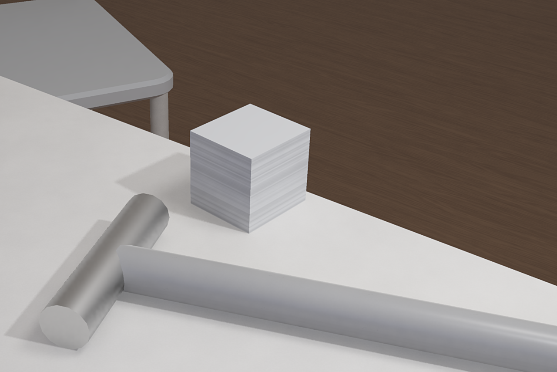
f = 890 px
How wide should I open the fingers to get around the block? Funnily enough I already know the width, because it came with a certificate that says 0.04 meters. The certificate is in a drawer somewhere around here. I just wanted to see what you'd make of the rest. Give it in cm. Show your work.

Actual span ≈ 4.0 cm (given)
No estimate is needed, so the answer is 4.0 cm.
